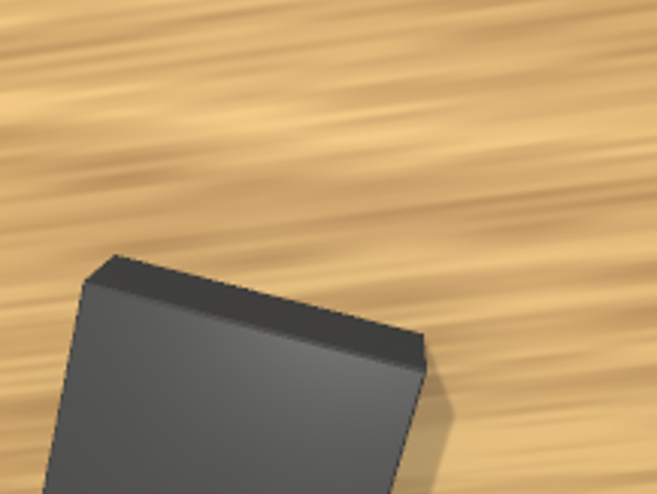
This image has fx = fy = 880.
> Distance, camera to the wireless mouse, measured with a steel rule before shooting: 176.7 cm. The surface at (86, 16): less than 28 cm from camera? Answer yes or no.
Yes
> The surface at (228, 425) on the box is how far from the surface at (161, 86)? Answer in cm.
8
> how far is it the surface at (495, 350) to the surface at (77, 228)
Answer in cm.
10.6
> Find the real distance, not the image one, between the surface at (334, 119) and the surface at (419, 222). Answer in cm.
3.2
